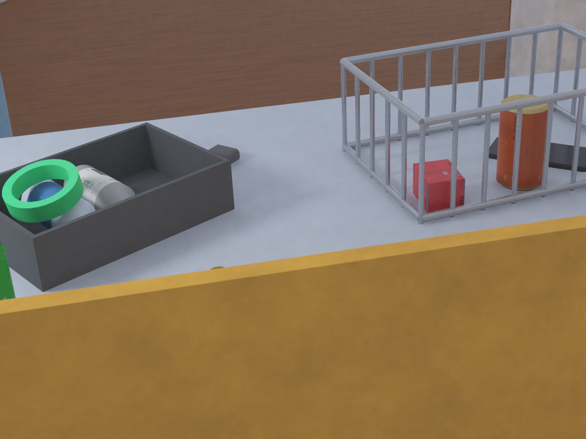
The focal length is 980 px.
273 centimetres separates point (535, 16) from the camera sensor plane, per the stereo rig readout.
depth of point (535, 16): 273 centimetres
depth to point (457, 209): 131 centimetres
